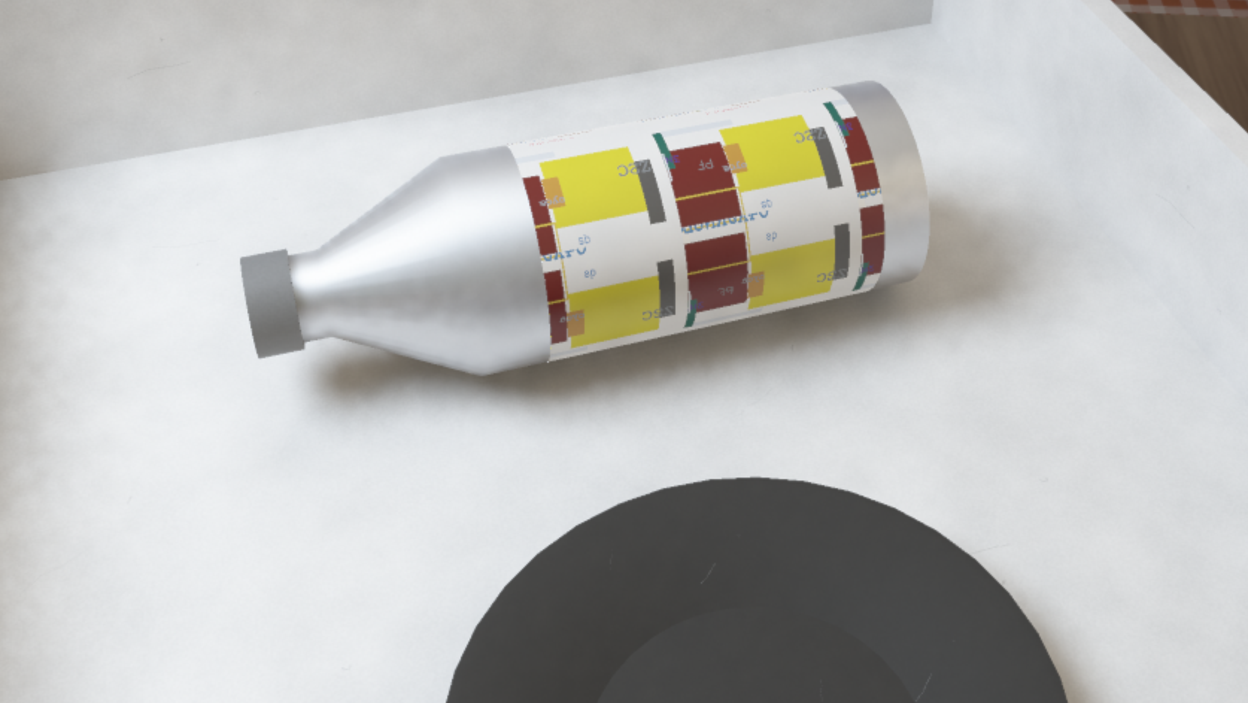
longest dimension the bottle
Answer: It comes to about 7.9 in.
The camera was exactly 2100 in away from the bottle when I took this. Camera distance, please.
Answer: 2100 in can't be right. It looks like about 16.9 in.
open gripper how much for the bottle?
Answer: Looks like 2.5 in.
